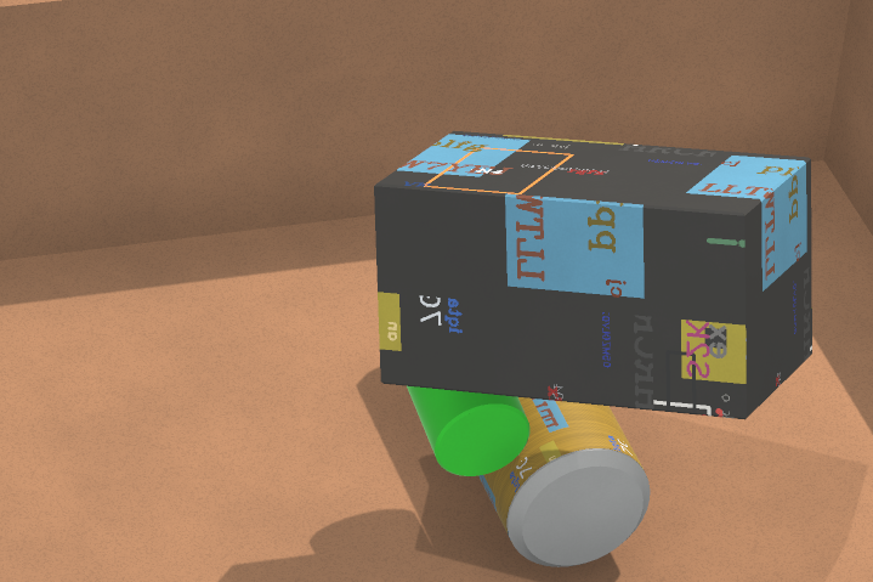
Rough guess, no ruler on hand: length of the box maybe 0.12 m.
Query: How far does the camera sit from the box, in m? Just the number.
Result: 1.51
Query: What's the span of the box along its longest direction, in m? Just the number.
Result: 0.15
